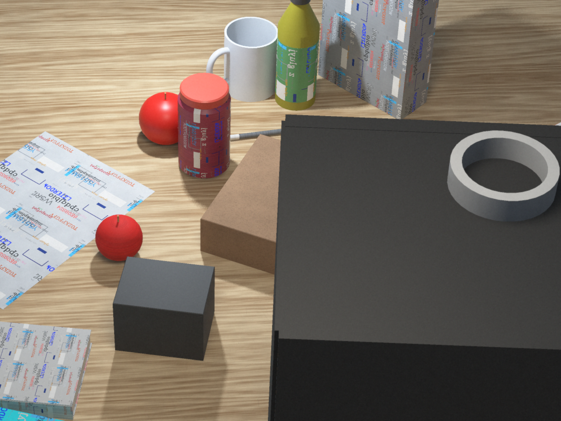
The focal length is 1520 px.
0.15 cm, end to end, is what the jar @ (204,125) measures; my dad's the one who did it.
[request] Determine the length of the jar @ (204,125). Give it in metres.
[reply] Roughly 0.15 meters. The 0.15 cm figure must have the wrong number or unit.
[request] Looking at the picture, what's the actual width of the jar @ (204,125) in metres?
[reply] 0.07 meters
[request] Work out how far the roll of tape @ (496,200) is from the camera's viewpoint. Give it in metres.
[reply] 1.31 meters
